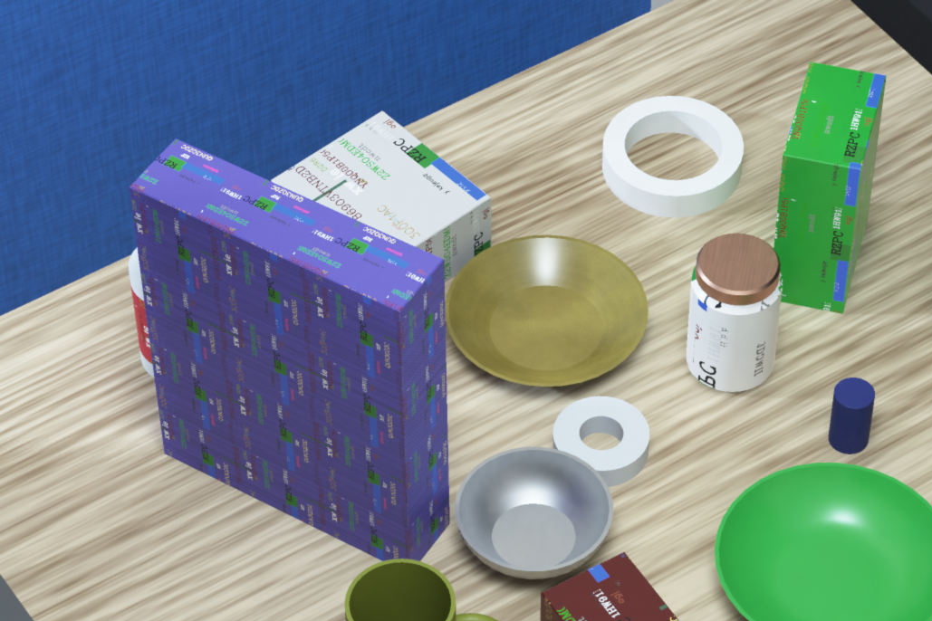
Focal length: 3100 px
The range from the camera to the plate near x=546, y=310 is 2.3 meters.
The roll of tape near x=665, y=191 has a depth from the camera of 2.4 meters.
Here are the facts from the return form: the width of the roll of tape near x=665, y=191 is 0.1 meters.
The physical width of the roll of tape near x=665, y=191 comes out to 0.1 meters.
